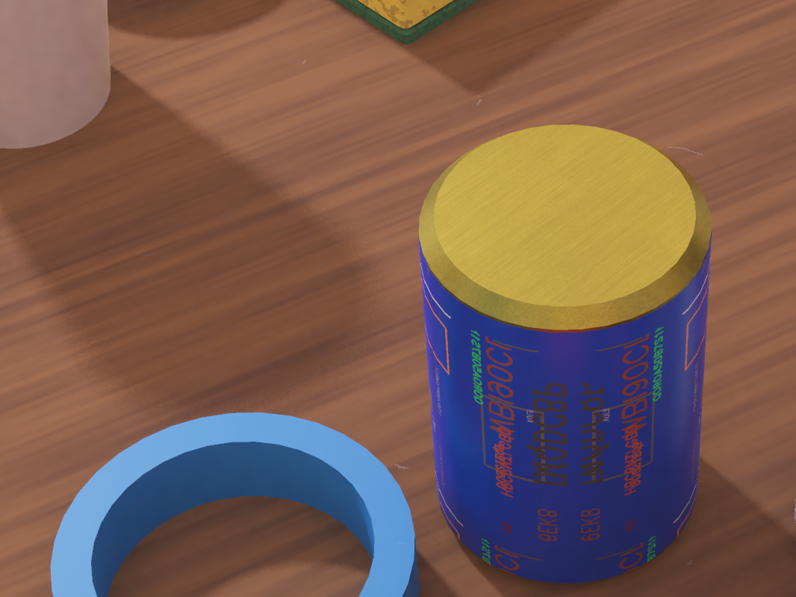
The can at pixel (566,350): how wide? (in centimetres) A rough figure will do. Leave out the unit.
7
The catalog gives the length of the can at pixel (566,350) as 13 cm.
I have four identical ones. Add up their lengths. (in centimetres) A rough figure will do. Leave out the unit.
52
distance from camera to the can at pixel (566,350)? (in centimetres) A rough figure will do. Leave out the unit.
58
